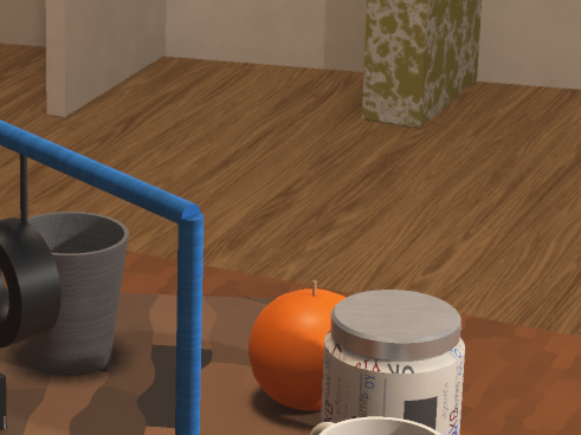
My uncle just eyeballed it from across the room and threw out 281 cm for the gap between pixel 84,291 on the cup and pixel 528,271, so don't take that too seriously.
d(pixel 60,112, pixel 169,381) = 270 cm.
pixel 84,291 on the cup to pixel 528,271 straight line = 216 cm.
